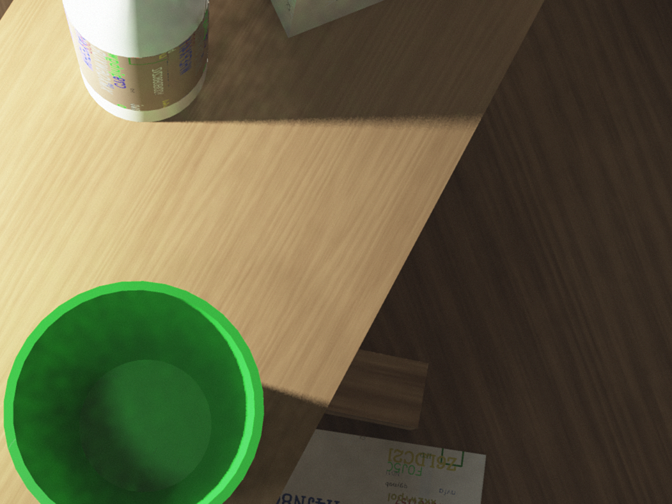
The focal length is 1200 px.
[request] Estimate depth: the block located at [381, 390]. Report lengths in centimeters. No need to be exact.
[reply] 91 centimetres
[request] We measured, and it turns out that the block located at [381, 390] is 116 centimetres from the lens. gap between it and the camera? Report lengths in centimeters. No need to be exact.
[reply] 116 centimetres
